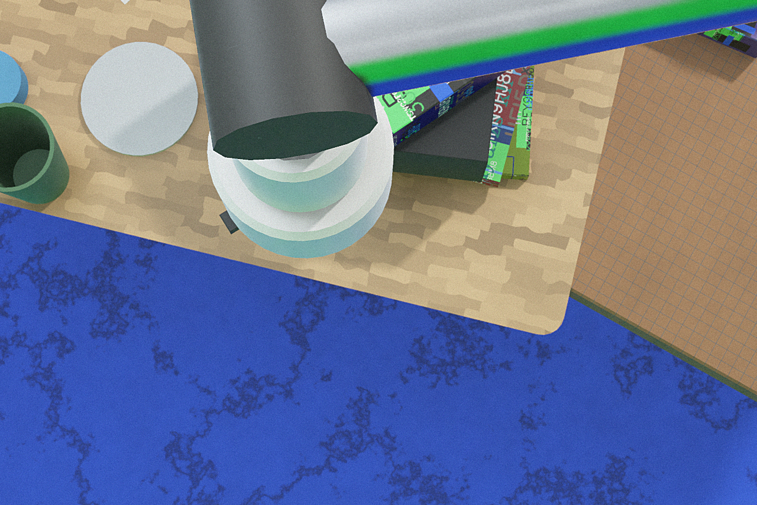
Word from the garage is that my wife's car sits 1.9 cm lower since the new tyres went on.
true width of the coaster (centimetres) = 9
